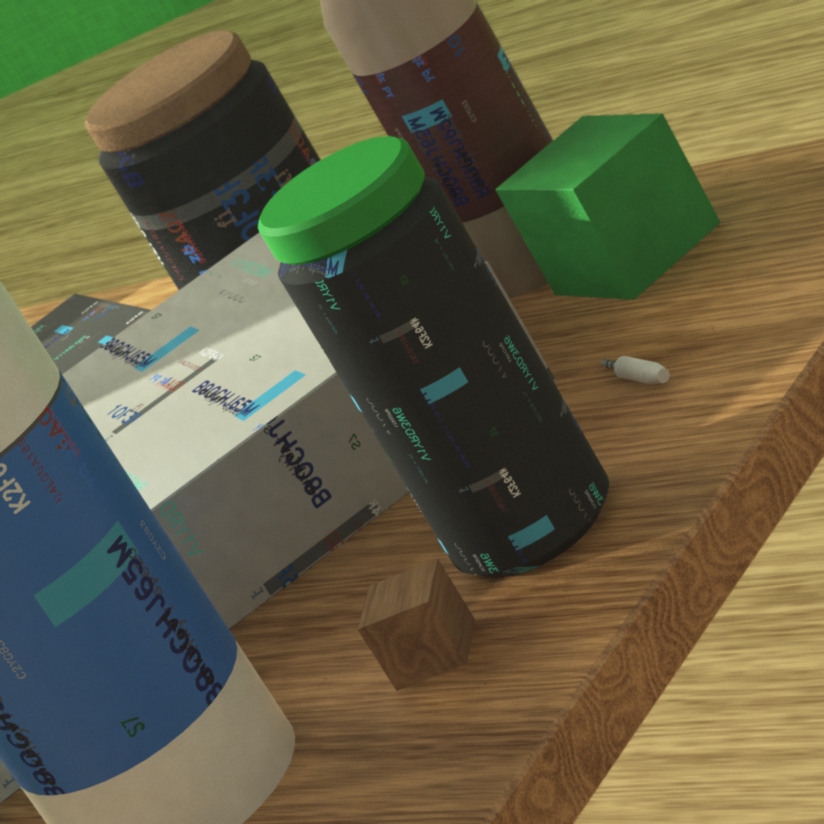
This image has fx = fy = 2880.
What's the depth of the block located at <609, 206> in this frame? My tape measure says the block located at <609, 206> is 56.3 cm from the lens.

56.3 cm.

